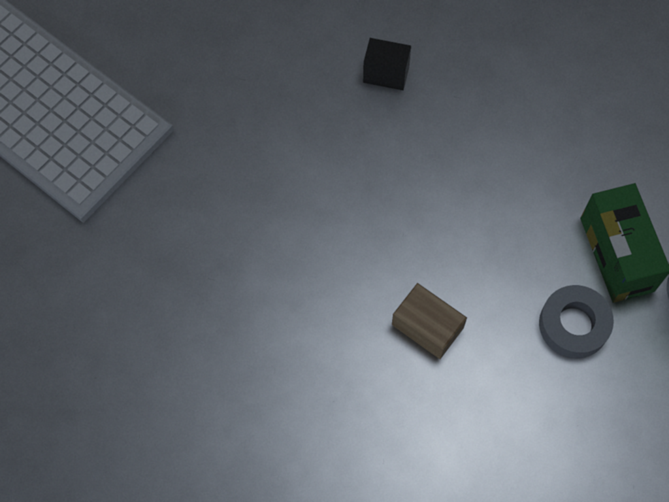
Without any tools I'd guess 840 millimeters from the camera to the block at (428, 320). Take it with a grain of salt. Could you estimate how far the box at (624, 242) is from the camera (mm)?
956
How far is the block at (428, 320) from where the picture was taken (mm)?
955
